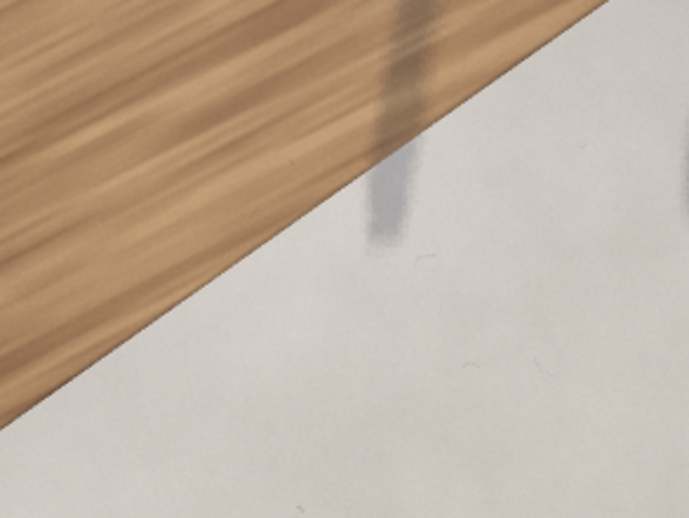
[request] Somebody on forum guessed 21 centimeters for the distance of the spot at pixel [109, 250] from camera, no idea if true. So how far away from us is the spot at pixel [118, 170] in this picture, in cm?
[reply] 20.7 cm
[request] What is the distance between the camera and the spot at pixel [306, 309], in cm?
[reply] 19.7 cm
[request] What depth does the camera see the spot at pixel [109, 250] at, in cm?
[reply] 20.6 cm
